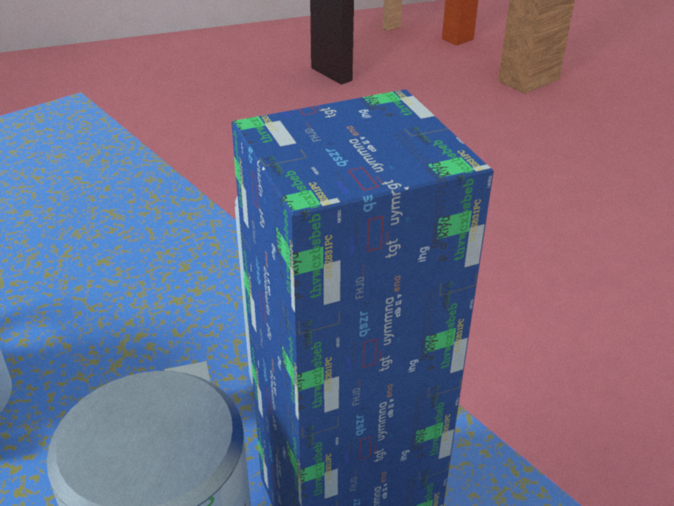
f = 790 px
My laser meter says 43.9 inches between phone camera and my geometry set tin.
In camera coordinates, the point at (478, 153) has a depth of 94 inches.
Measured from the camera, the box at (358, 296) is 10.7 inches away.
